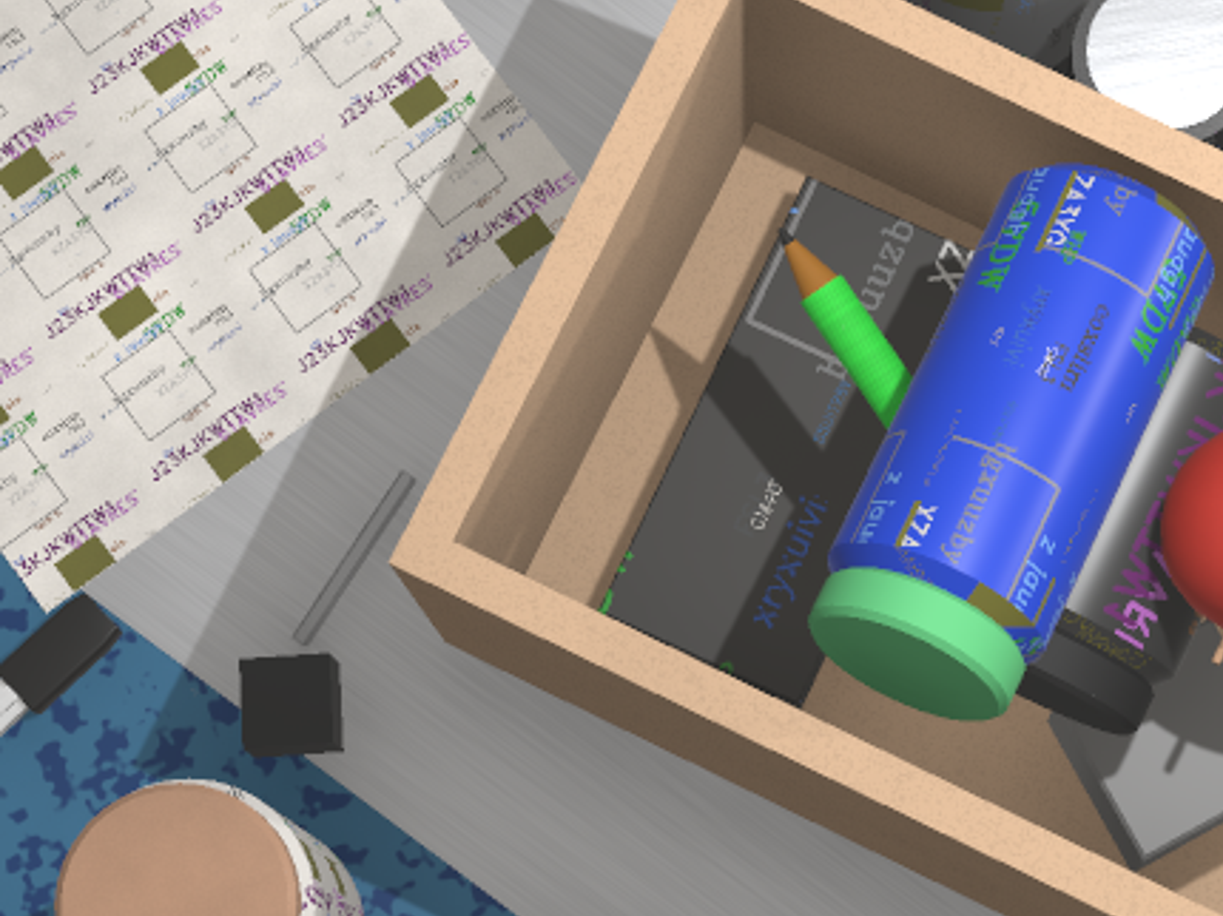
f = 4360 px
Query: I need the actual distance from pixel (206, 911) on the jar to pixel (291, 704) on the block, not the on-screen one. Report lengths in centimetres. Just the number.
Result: 14
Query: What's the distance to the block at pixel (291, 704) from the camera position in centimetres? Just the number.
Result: 130
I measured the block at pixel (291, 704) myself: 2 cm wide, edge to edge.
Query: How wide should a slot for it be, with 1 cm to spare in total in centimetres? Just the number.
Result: 3
